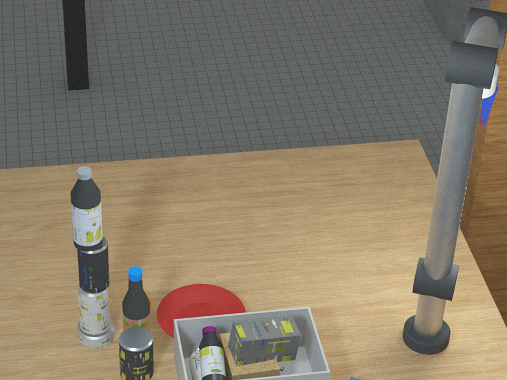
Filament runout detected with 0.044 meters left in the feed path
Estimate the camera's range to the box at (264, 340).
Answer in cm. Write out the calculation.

Actual size: about 15.5 cm
Opposite edges: (228, 344), (300, 337)
Size in the image = sqrt((300 - 228)^2 + (344 - 337)^2) = 72 px
Focal length: about 1280 px
Distance = focal length * actual size / size in the image = 1280 * 15.5 / 72 = 275.6 cm
